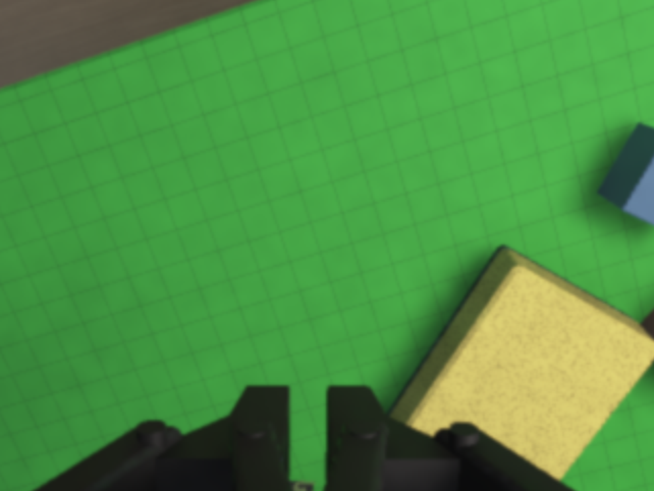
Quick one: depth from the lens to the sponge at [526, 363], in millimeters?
320
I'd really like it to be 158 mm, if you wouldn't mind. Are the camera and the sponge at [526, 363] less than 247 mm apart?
no
